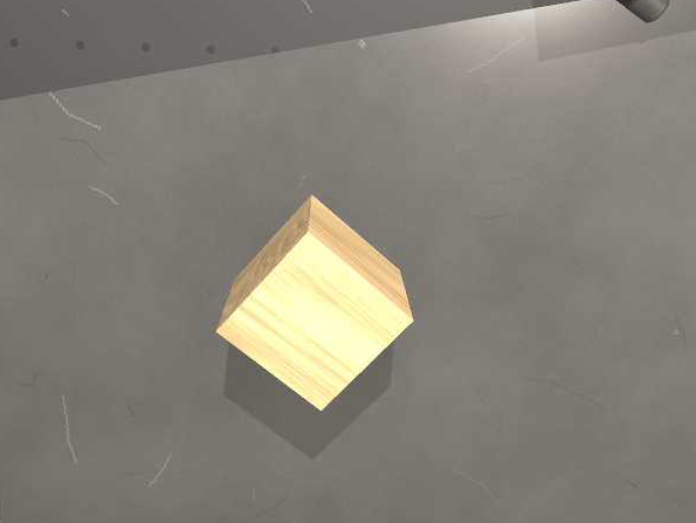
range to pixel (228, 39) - 198 millimetres
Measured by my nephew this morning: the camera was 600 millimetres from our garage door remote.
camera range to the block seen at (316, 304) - 185 millimetres
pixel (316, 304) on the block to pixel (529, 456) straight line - 119 millimetres
